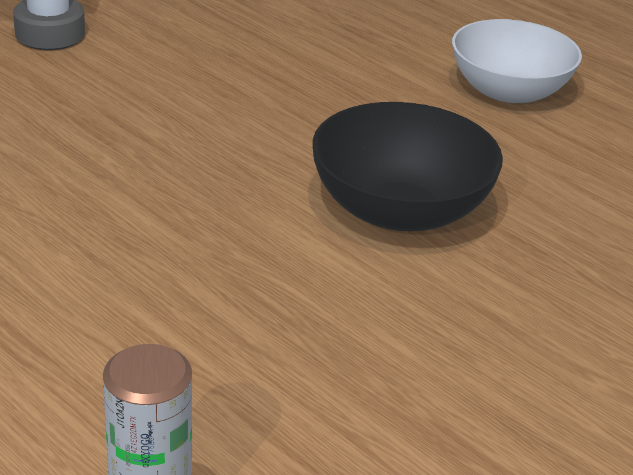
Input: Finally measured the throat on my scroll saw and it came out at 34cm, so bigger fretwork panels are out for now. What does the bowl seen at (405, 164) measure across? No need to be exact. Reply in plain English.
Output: My estimate is 17cm.
